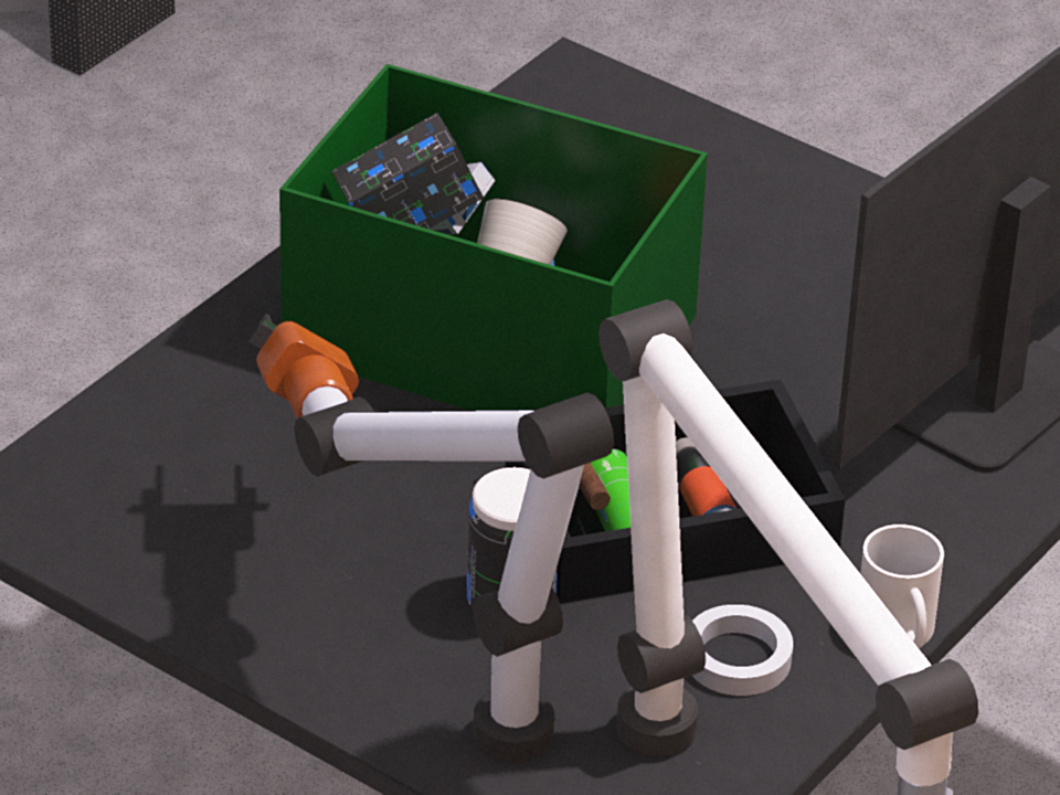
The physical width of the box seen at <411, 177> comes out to 0.12 m.
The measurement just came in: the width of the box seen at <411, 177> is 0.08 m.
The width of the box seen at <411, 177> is 0.08 m.
